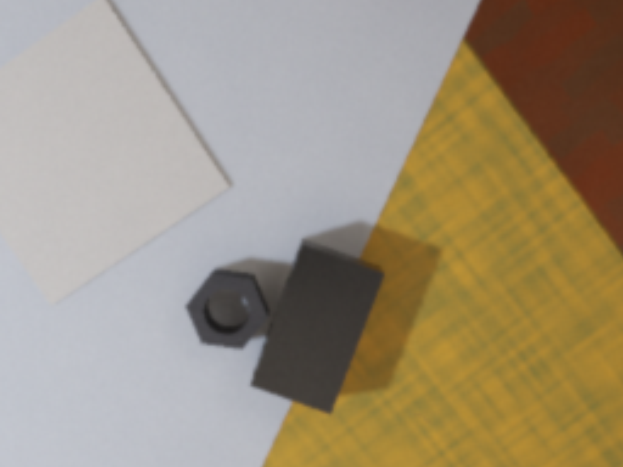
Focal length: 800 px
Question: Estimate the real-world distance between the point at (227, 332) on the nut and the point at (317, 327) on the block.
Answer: about 4.2 centimeters

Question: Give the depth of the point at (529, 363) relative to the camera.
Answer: about 37.3 centimeters

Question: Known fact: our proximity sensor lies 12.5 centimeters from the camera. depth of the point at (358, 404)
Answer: about 37.4 centimeters

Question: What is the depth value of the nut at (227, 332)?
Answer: about 35.7 centimeters

